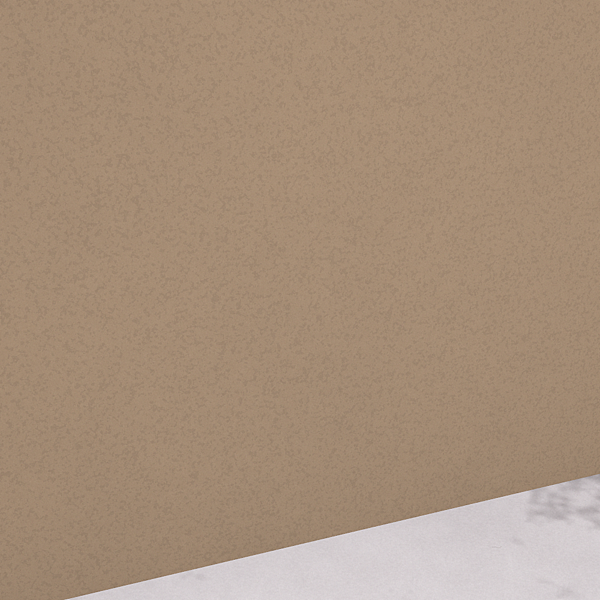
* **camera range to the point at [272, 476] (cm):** 22.2
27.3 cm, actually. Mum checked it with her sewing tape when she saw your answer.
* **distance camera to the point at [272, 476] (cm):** 27.3
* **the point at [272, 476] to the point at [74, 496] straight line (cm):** 5.5
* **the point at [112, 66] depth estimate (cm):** 21.7
